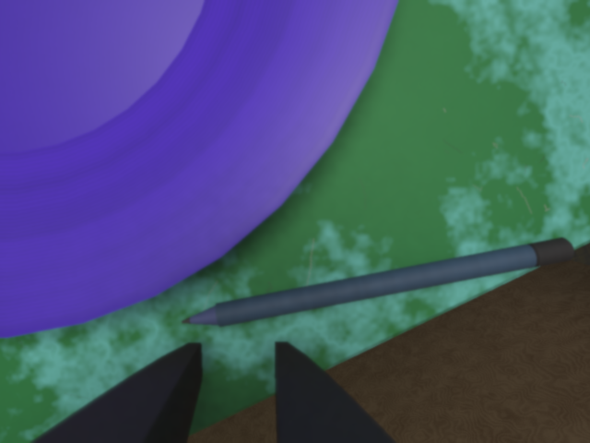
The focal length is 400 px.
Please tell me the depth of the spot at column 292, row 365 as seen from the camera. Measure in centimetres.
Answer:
10.2 cm.
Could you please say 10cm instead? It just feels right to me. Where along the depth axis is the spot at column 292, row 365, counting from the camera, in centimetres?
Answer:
10.2 cm.
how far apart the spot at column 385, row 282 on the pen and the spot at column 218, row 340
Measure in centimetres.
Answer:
5.6 cm.
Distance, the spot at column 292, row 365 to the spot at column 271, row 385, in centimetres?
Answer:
3.5 cm.
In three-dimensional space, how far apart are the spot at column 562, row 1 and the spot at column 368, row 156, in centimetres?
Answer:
7.4 cm.
